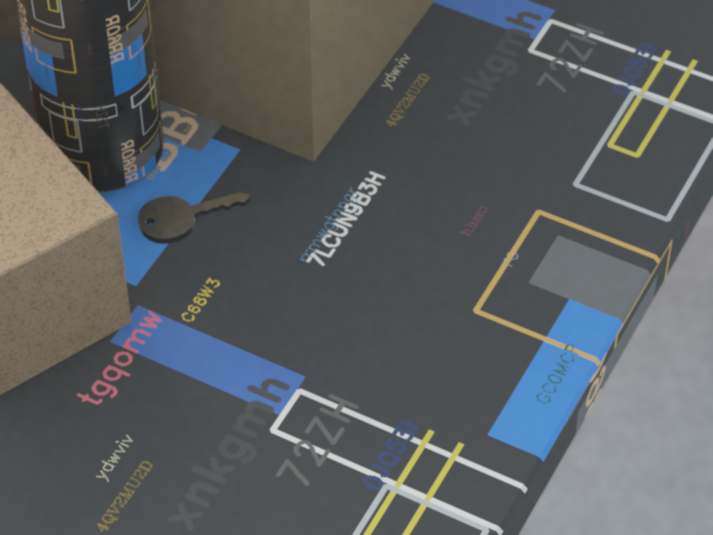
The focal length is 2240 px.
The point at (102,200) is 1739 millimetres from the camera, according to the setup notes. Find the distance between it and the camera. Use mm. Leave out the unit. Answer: 1739
